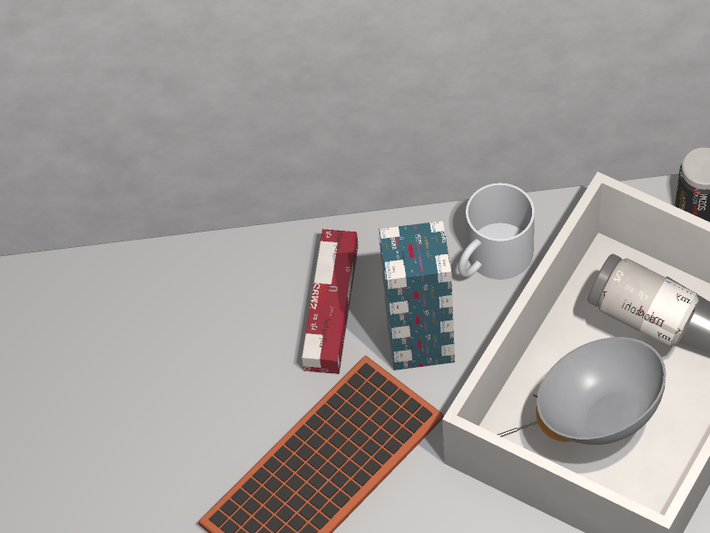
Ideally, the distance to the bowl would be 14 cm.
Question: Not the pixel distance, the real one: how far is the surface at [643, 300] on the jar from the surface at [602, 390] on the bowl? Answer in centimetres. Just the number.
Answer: 12

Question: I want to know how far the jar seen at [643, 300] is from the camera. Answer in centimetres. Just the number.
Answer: 269

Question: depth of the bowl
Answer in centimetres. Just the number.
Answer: 269

